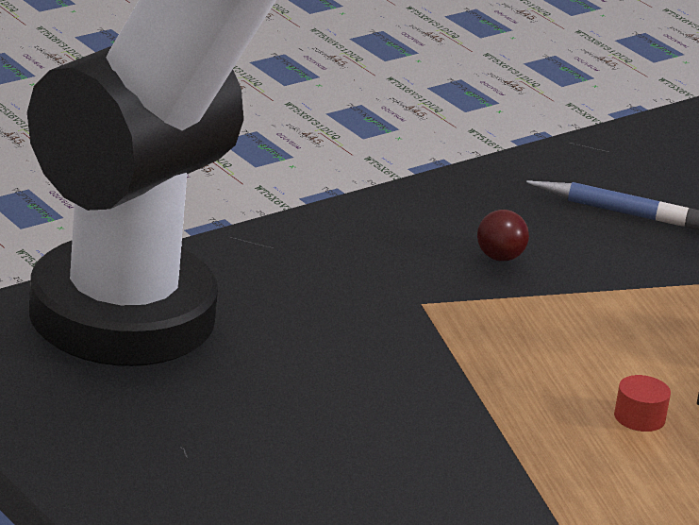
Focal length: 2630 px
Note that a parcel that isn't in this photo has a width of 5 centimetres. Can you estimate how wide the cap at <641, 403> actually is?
3 centimetres
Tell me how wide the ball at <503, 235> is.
4 centimetres
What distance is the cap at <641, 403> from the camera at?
180 centimetres
